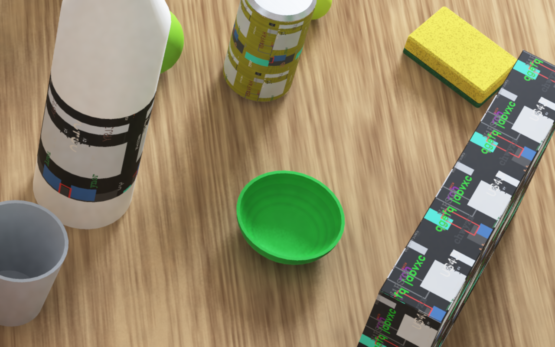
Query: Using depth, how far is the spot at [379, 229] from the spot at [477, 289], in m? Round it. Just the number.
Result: 0.1
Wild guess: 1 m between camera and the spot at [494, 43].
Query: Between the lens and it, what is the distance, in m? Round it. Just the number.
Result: 2
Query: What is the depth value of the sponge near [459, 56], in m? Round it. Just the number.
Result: 2
